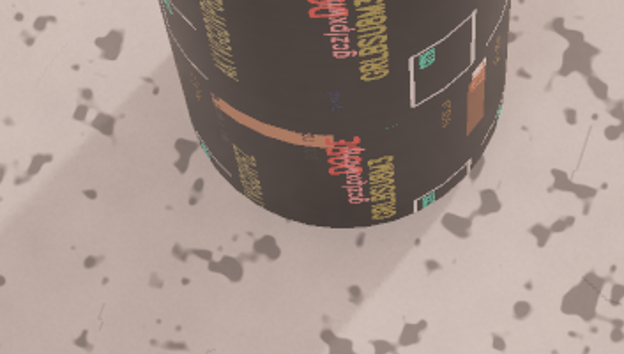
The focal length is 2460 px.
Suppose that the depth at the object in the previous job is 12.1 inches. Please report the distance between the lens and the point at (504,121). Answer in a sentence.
Its depth is about 18.5 inches.

